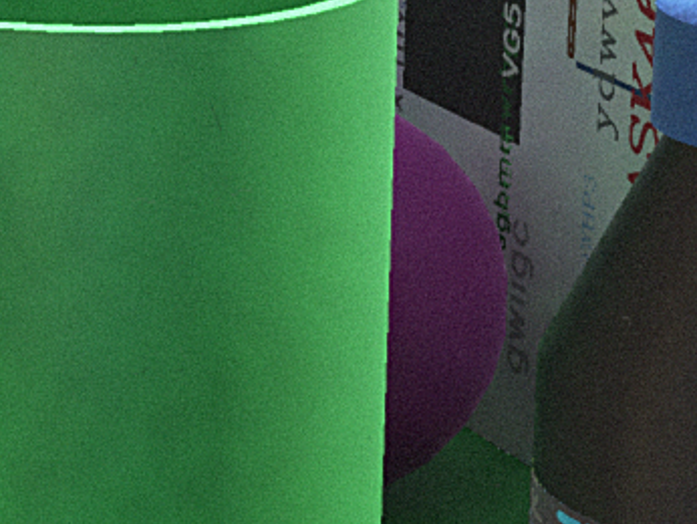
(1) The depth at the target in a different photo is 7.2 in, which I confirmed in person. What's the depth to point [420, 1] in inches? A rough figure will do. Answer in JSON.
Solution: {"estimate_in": 28}
